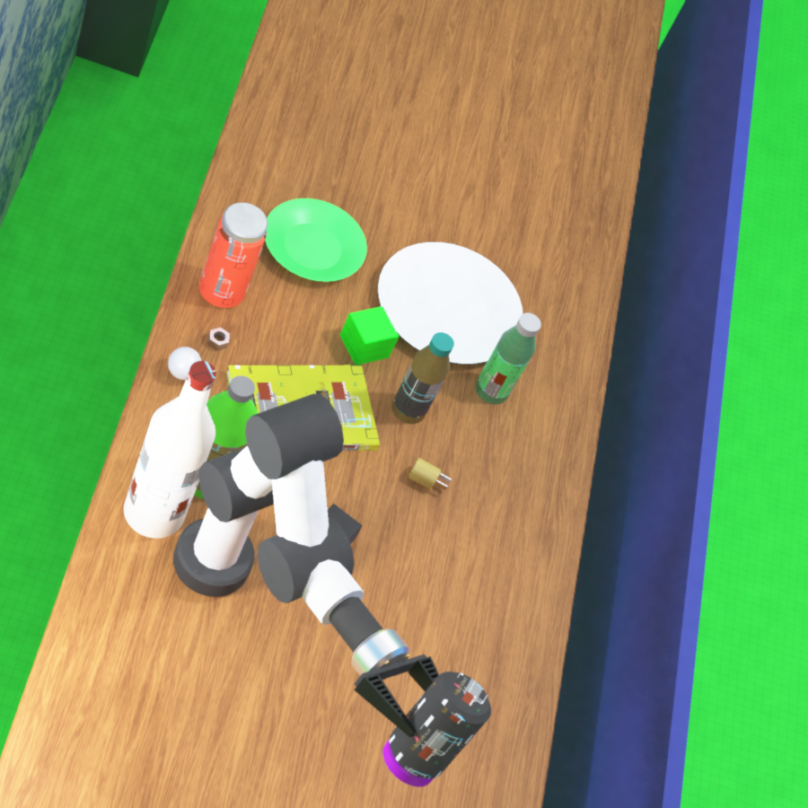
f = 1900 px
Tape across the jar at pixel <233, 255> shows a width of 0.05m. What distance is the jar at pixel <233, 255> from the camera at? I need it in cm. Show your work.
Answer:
True size = 5.0 cm (given)
Edges: (211, 247), (256, 262)
Apparent size = sqrt((256 - 211)**2 + (262 - 247)**2) = 47 px
Depth = focal length * true size / apparent size = 1900 * 5.0 / 47 = 202.1 cm
